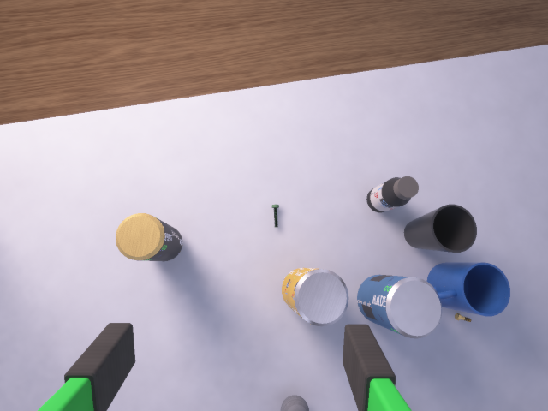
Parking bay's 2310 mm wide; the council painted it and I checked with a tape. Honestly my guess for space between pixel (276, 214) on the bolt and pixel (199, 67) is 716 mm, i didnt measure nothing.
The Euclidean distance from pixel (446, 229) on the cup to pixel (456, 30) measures 1354 mm.
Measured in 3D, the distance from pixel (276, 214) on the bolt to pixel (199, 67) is 999 mm.
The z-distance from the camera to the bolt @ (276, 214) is 515 mm.
